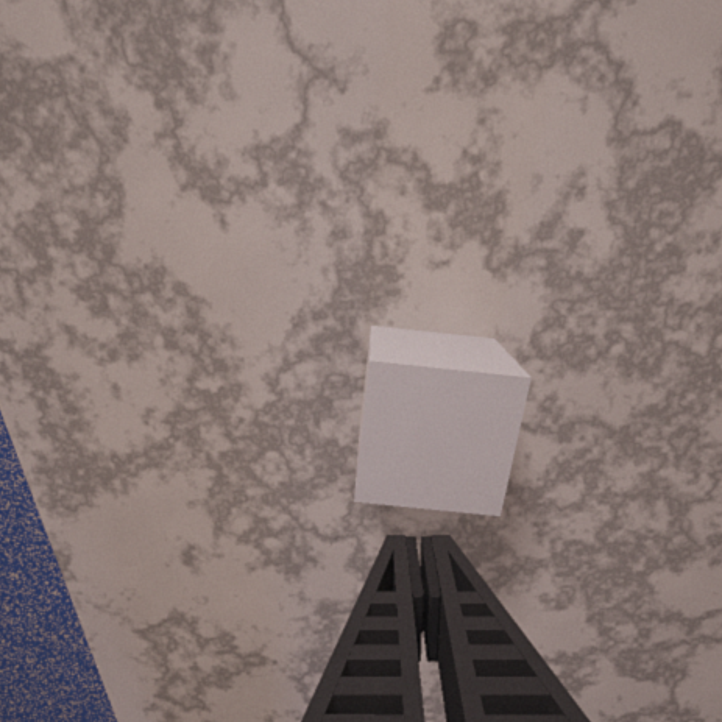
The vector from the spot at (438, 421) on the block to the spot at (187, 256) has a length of 13cm.
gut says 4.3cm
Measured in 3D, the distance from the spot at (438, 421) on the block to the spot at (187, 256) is 13cm.
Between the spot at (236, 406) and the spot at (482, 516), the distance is 13.6cm.
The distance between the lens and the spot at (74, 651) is 122.6cm.
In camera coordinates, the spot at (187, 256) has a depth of 21.9cm.
